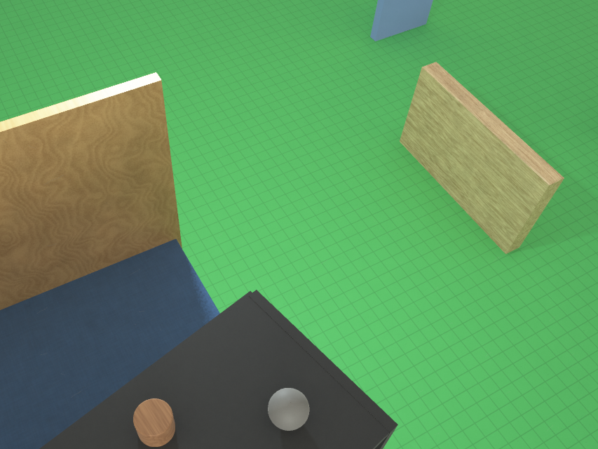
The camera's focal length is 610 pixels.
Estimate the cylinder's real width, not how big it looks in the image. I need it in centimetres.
About 3.5 cm.
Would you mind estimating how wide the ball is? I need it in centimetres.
About 3.8 cm.
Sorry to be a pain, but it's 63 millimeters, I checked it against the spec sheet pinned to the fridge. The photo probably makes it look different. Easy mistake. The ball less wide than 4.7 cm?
No.
